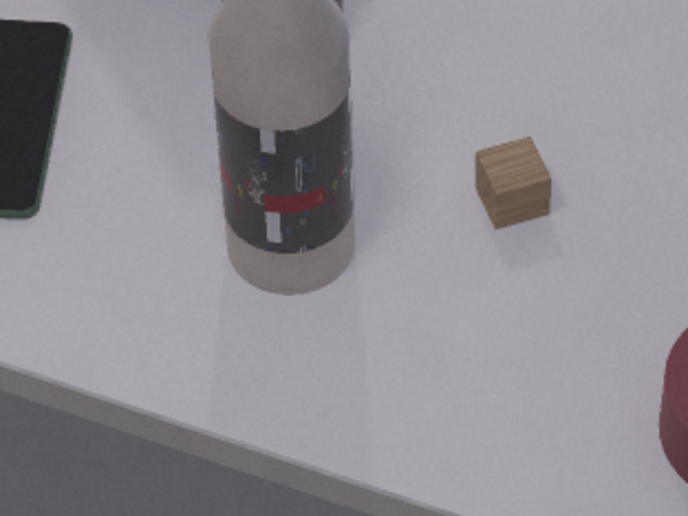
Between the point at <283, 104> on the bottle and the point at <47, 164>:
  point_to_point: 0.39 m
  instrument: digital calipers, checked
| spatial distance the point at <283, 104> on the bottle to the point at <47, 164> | 0.39 m. |
